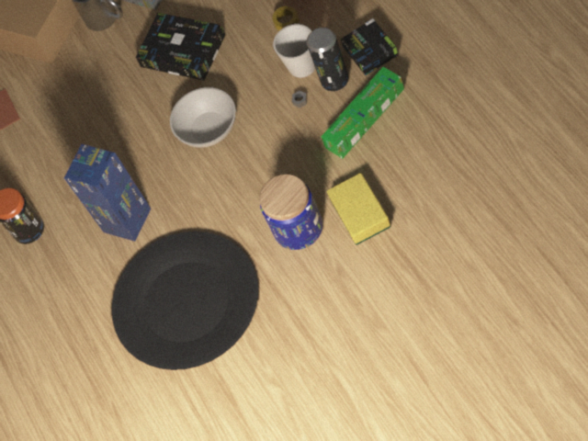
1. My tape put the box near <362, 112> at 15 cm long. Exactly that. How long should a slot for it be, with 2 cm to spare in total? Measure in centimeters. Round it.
17
